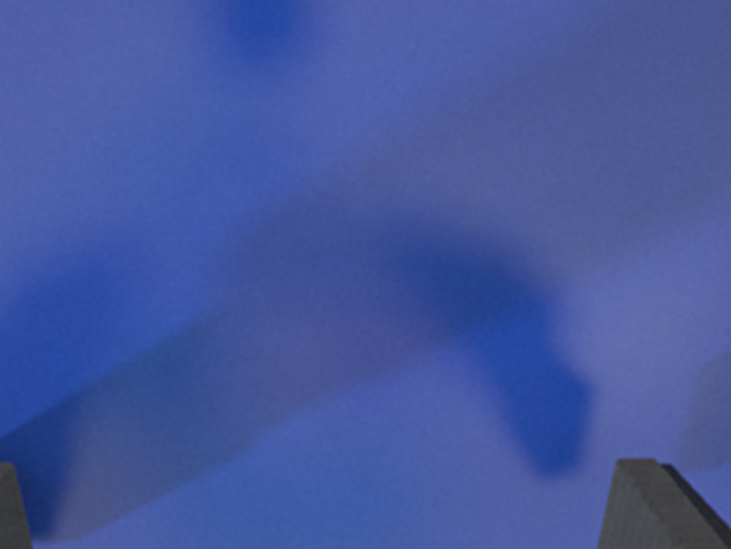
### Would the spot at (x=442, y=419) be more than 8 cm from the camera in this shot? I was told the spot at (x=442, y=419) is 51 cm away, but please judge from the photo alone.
Yes

